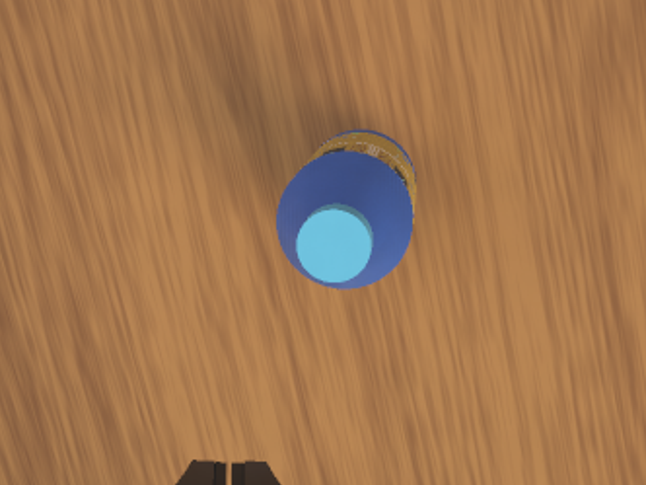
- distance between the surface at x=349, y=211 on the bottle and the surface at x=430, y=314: 17.6 cm.
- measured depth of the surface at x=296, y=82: 54 cm.
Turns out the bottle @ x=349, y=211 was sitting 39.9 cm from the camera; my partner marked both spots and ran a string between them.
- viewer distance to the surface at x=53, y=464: 60.6 cm.
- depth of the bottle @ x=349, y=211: 39.9 cm.
